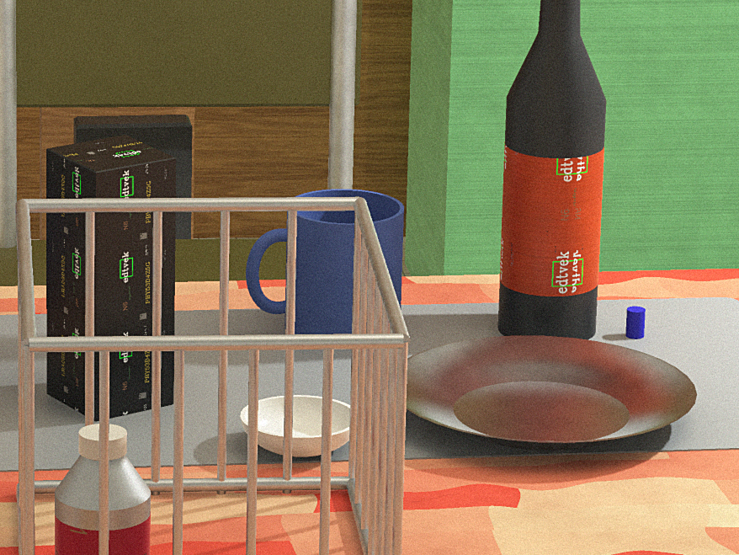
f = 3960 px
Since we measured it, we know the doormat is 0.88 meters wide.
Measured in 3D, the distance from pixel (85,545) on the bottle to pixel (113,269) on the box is 0.4 meters.
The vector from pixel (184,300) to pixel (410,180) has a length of 2.7 meters.
